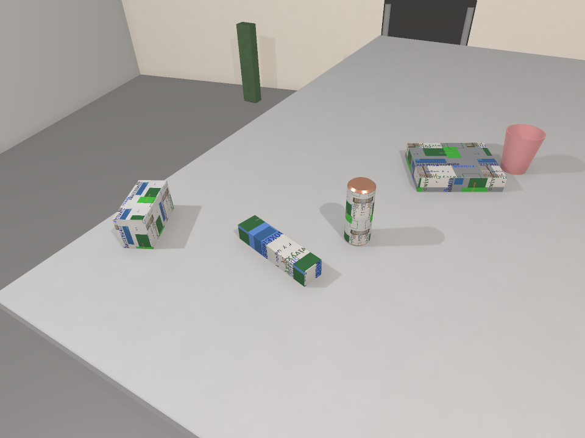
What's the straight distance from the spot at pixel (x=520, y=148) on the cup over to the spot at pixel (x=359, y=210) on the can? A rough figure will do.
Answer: 19in
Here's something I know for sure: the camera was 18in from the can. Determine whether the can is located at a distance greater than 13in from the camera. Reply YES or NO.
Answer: YES
